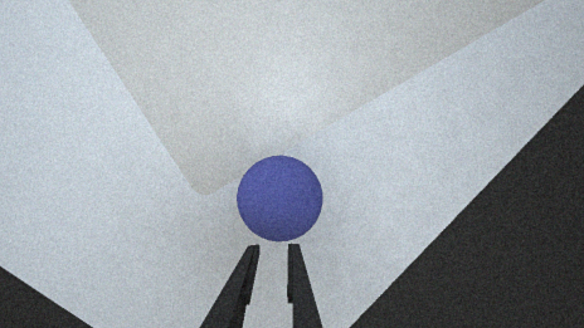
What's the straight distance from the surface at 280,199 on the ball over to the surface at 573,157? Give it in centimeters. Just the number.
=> 138.1
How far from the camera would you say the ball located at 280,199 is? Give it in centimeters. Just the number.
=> 19.3
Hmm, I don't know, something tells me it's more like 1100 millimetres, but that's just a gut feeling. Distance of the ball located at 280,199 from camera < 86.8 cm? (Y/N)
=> Y
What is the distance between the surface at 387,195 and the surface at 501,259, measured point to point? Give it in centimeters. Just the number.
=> 117.5
